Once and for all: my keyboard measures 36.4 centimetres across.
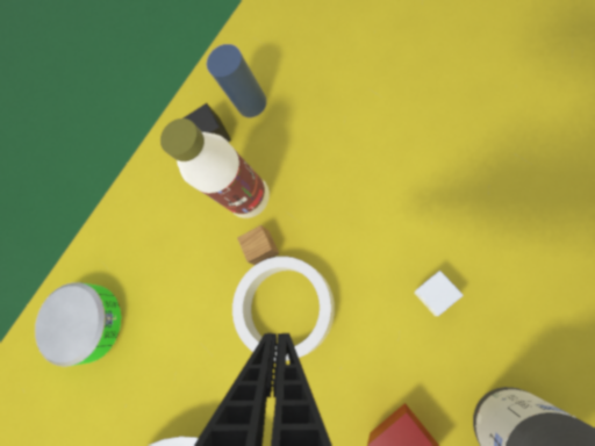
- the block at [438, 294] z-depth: 33.4 centimetres.
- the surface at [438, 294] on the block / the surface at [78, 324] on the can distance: 35.5 centimetres.
